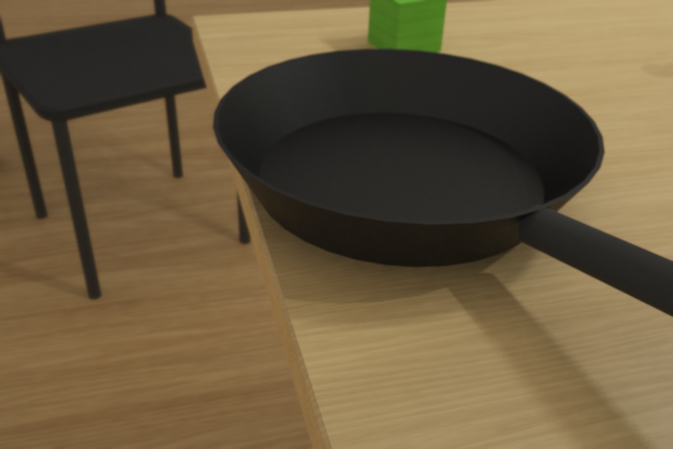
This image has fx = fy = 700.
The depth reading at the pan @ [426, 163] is 18.8 inches.
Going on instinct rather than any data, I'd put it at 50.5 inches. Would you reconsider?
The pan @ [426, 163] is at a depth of 18.8 inches.
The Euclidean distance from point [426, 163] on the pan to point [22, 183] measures 68.2 inches.
